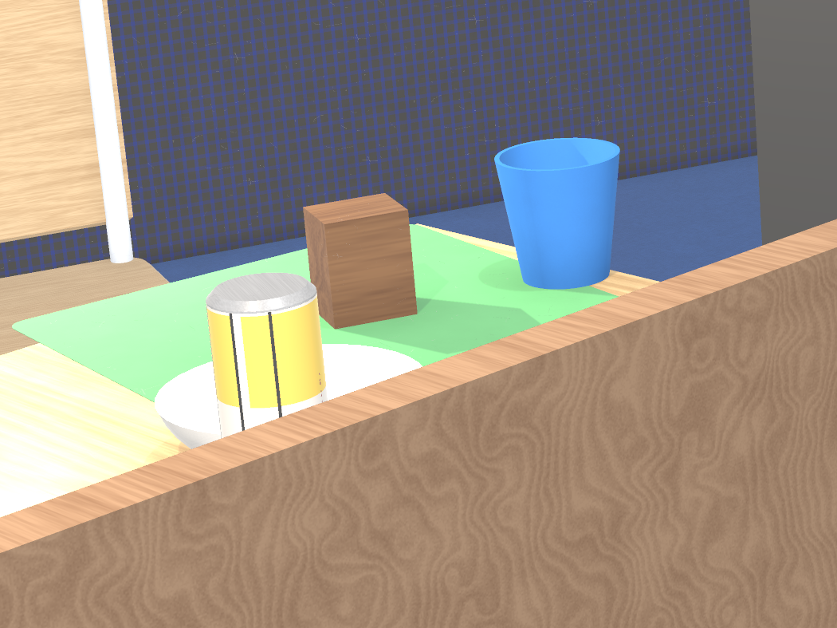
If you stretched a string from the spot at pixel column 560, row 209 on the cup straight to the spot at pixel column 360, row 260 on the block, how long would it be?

0.13 metres

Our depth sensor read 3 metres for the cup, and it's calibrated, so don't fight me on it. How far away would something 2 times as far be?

6 metres

